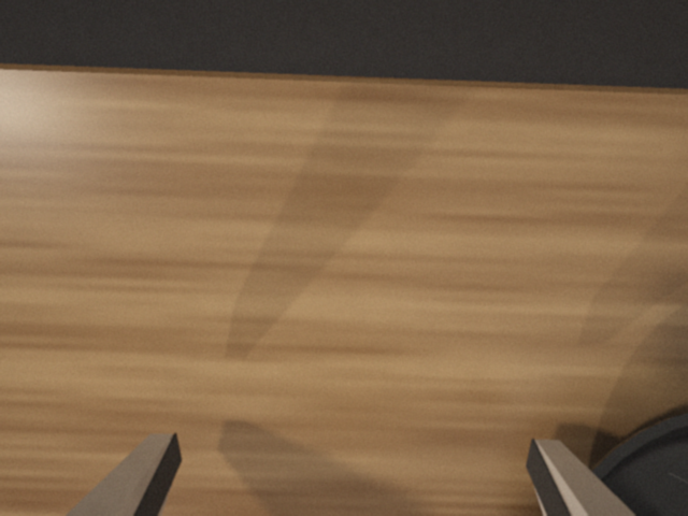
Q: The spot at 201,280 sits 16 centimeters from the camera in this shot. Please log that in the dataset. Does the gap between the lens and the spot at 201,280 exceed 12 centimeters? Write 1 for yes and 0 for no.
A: 1
